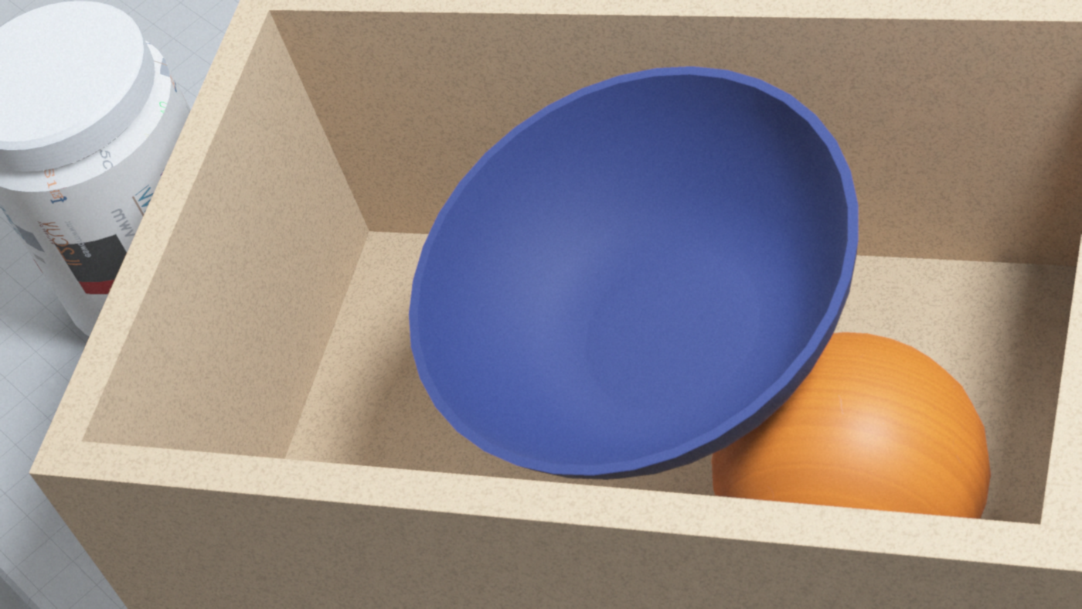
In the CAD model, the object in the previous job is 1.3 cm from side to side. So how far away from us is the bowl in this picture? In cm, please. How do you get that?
Actual size ≈ 13.8 cm
Edge pixels: (423, 383), (849, 169)
Size in the image = √((849 - 423)² + (383 - 169)²) = 477 px
Focal length ≈ 2250 px
Depth = focal length · actual size / size in the image = 2250 · 13.8 / 477 = 65.1 cm
